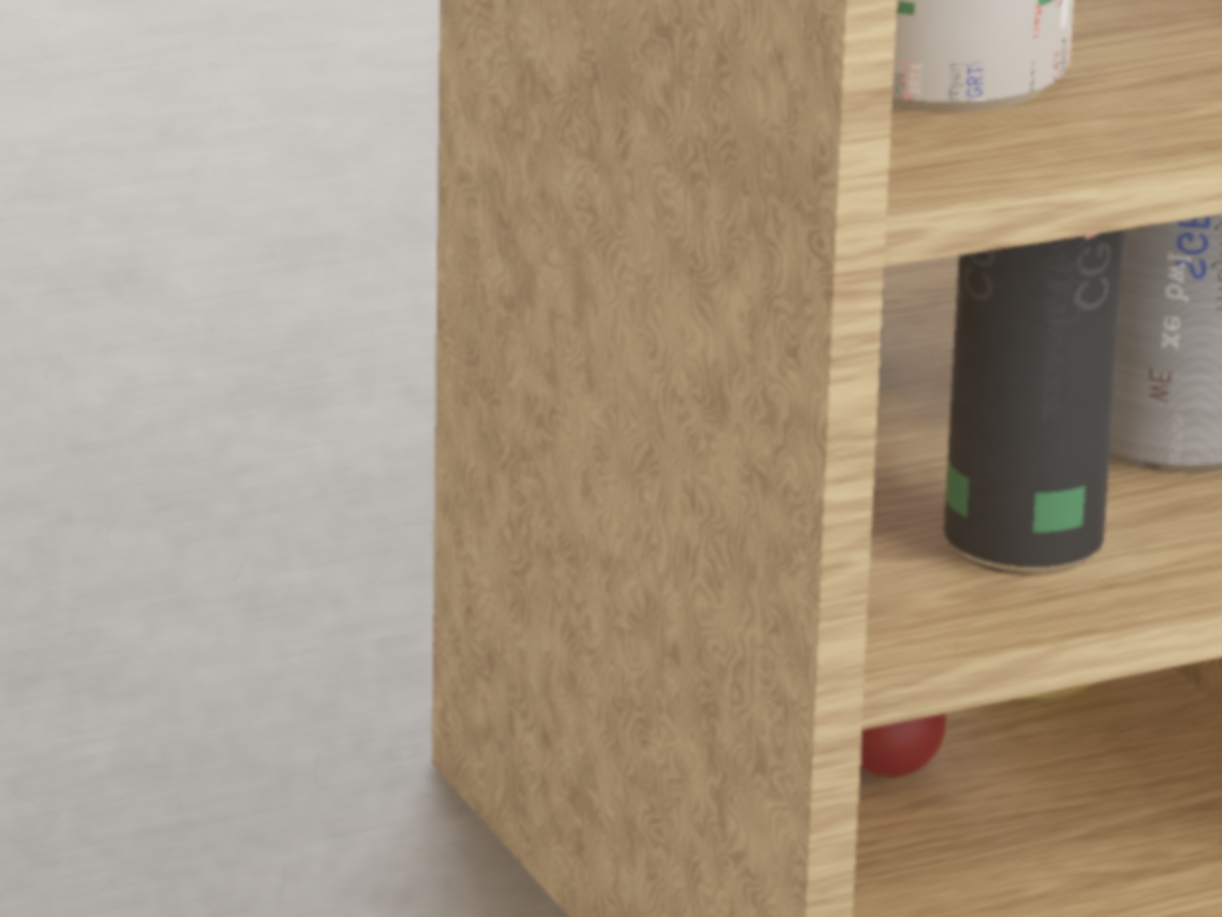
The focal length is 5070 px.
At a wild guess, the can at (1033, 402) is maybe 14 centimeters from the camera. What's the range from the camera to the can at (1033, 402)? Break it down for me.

Actual size ~ 5.3 cm
Endpoints: (949, 394), (1113, 404)
Size in pixels = sqrt((1113 - 949)**2 + (404 - 394)**2) = 164 px
Distance from the camera = focal length * actual size / size in pixels = 5070 * 5.3 / 164 = 163.8 cm
